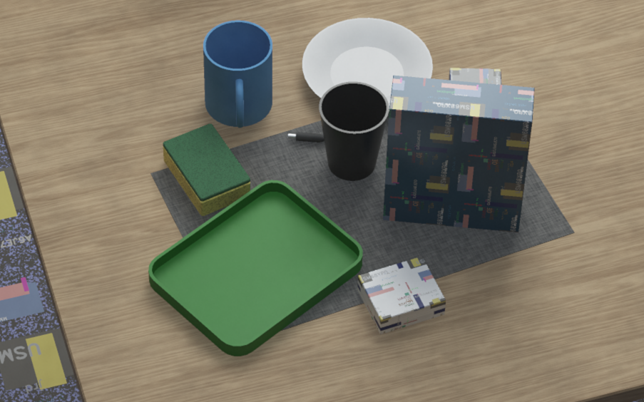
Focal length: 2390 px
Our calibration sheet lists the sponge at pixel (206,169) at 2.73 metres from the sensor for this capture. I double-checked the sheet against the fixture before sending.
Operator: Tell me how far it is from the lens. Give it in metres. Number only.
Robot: 2.73
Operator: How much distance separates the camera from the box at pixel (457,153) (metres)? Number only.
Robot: 2.63
